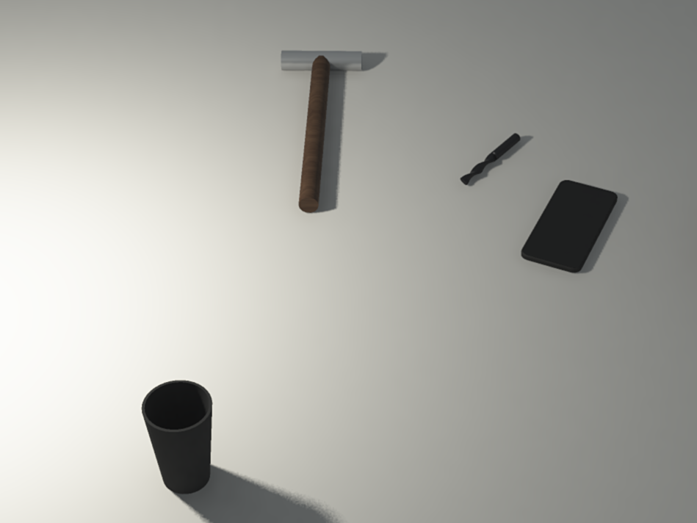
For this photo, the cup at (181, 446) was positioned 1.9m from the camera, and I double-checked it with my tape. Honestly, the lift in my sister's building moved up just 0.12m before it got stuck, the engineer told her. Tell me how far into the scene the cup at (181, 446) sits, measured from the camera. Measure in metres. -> 1.9m.
